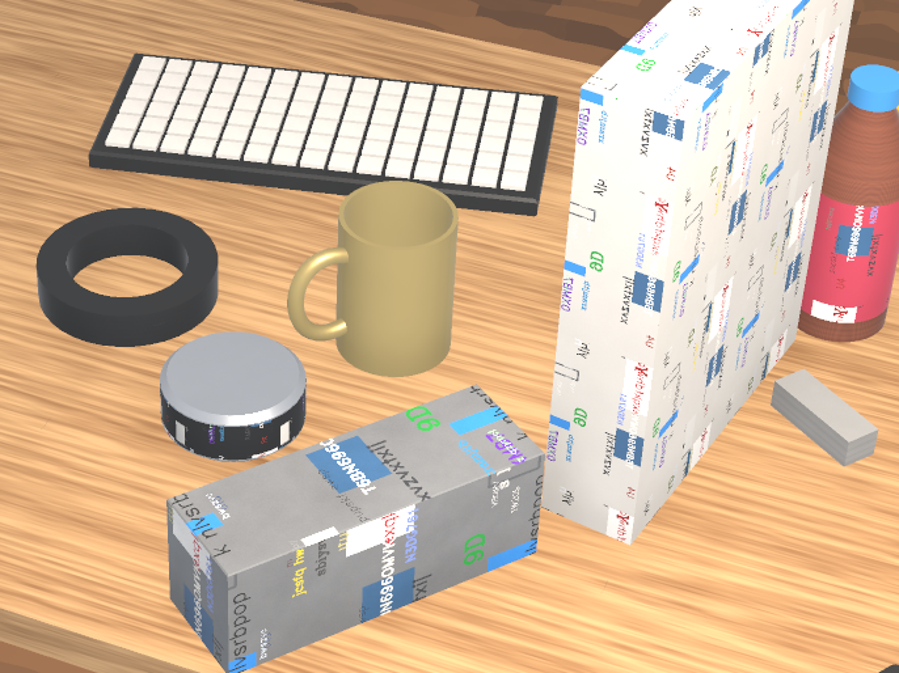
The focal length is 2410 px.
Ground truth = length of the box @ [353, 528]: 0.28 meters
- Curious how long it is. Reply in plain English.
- The overall length of the box @ [353, 528] works out to 0.28 meters.
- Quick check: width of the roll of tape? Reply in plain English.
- In reality, the roll of tape is 0.15 meters wide.
